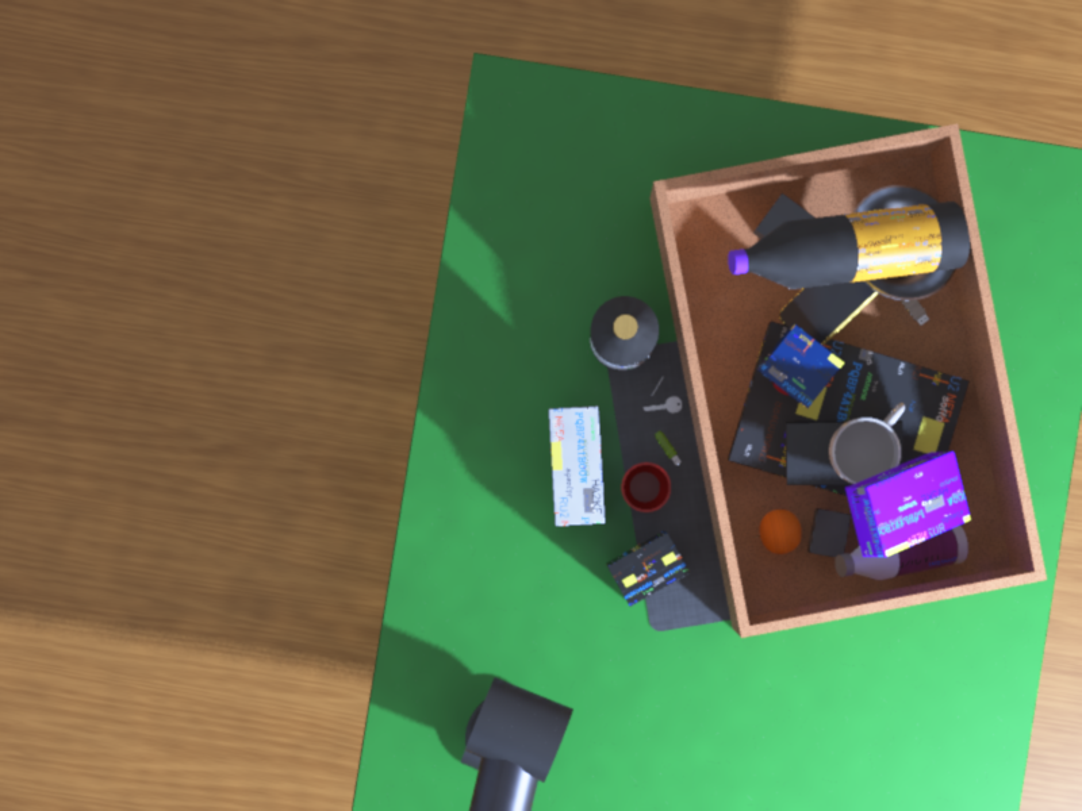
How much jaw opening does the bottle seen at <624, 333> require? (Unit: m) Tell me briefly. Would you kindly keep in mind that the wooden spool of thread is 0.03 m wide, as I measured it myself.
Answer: Something like 0.09 m.
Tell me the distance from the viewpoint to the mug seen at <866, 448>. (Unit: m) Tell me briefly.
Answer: Maybe 3.93 m.
